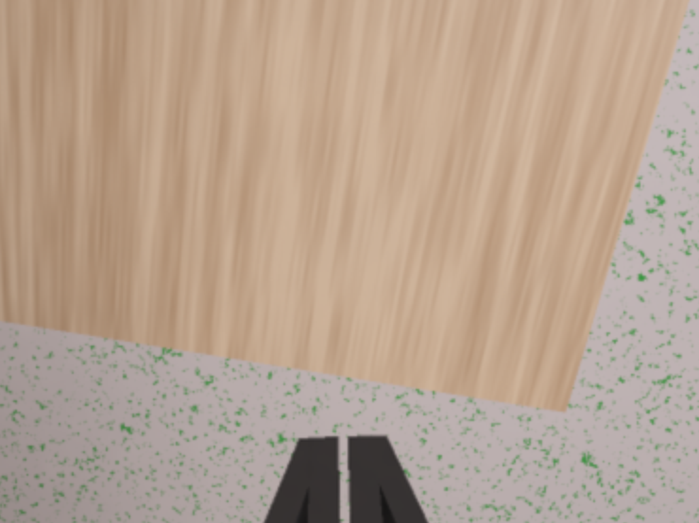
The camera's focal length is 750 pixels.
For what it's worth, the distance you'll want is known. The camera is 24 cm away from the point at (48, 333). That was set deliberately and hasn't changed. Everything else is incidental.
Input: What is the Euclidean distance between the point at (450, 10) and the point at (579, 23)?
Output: ~3.4 cm.
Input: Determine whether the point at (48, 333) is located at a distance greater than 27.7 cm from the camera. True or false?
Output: False.
